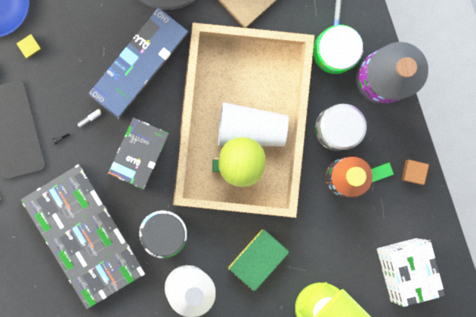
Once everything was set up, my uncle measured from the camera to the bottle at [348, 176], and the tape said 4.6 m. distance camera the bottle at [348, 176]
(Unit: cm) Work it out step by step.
Distance from the camera ≈ 460.0 cm (from the question)
So the depth is 460.0 cm.
